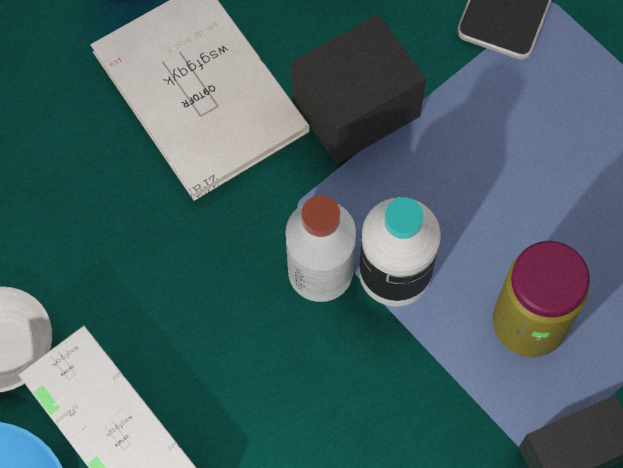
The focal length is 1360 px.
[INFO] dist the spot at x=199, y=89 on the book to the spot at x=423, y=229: 27.4 cm
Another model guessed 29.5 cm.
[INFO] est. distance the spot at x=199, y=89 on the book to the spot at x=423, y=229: 27.4 cm
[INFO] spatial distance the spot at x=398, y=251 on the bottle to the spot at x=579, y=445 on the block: 20.9 cm
